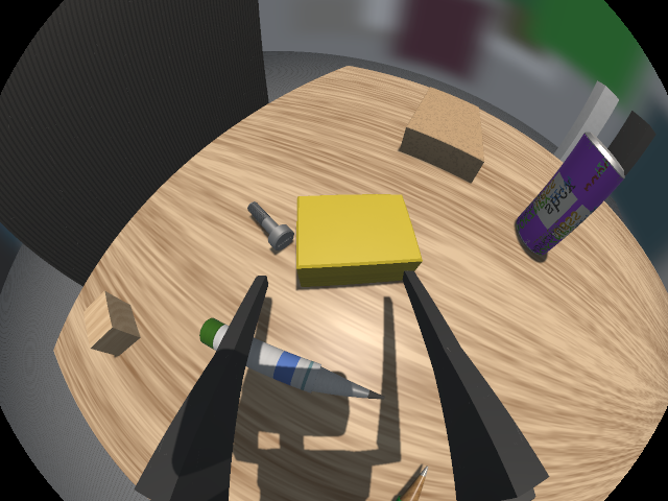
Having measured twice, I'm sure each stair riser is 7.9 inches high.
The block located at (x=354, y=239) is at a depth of 5.4 inches.
